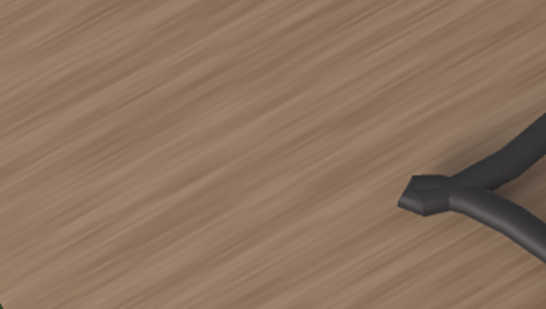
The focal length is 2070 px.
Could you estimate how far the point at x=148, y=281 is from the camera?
35.7 centimetres
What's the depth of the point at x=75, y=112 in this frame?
37.2 centimetres
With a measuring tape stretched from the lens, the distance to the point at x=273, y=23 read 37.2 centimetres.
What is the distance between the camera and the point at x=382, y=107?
36.2 centimetres
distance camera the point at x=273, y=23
37.2 centimetres
